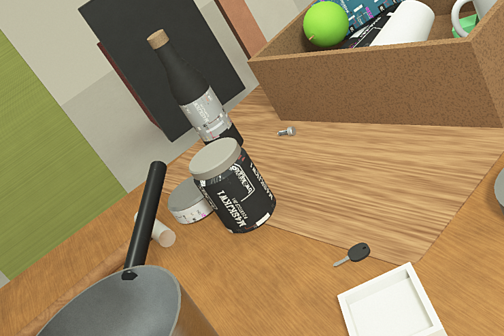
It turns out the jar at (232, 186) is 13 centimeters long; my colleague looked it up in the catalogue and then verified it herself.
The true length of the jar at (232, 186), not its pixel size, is 13 centimeters.
